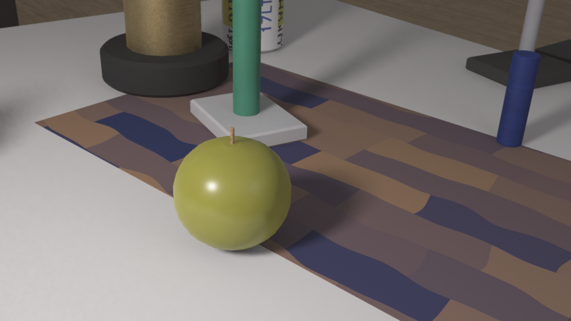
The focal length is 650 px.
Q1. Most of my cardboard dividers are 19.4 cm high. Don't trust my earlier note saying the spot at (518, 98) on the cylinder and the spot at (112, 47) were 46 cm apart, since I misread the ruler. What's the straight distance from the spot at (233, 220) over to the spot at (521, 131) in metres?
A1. 0.298 m

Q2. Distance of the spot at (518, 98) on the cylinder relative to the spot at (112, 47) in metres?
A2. 0.391 m

